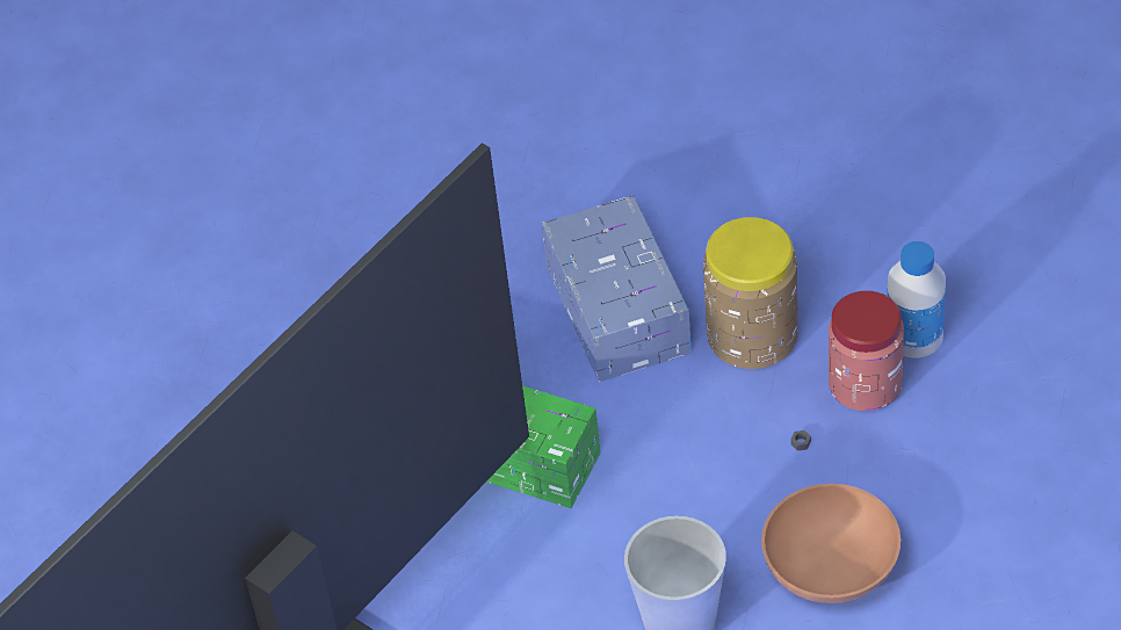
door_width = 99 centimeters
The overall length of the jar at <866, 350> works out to 11 centimeters.
